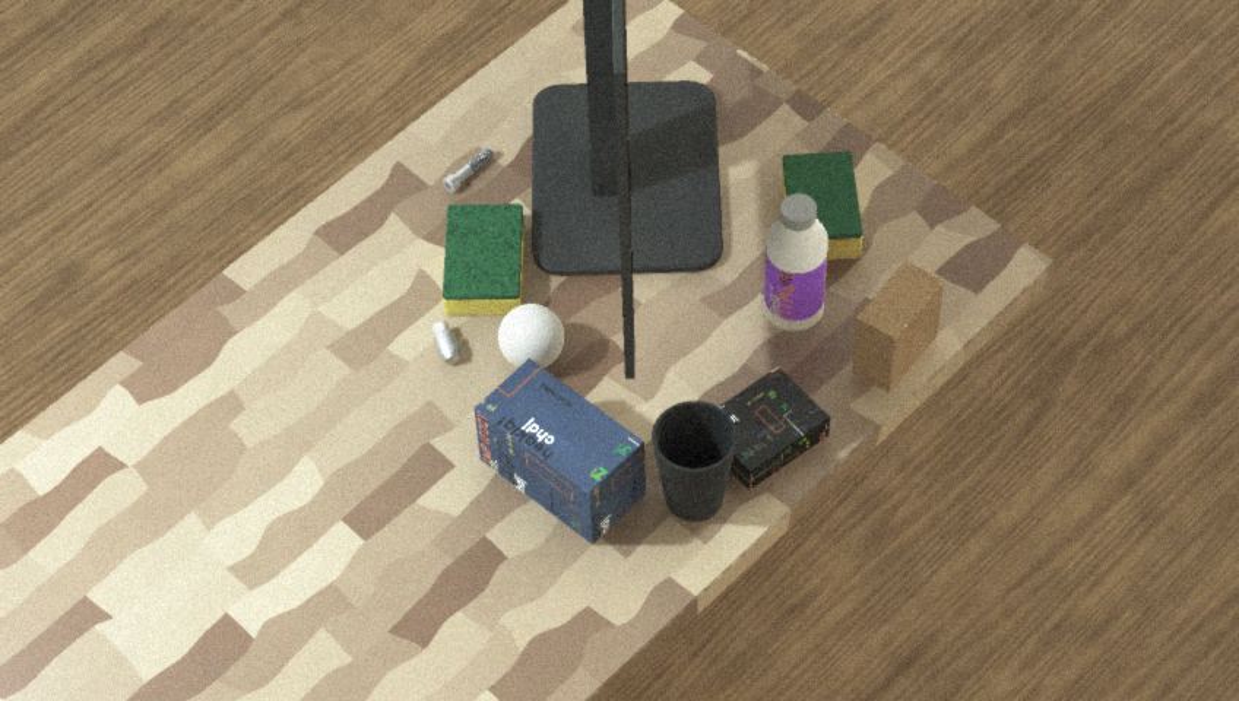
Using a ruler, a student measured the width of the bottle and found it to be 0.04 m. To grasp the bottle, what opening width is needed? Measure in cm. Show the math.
Physical span = 4.0 cm (as stated)
So the width is 4.0 cm.
